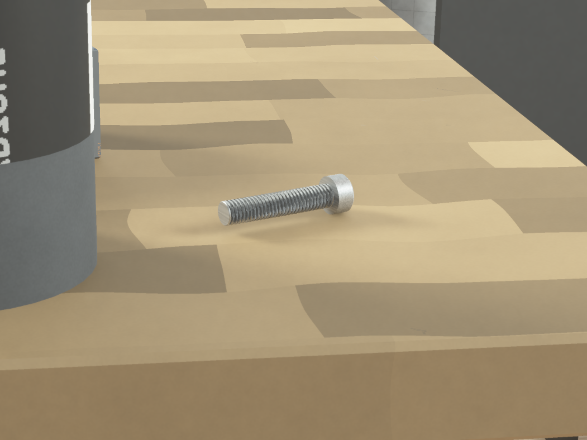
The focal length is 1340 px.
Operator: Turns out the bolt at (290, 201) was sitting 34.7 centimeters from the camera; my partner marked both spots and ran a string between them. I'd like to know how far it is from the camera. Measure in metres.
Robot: It's 0.347 m away.
